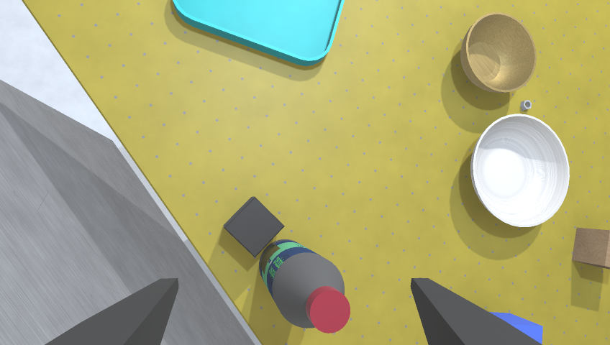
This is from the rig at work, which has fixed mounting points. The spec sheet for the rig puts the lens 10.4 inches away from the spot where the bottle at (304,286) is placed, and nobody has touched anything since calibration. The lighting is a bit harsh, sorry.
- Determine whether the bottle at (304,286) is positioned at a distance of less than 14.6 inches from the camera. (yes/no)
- yes
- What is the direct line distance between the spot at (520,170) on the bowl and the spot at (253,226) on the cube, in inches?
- 13.8 inches
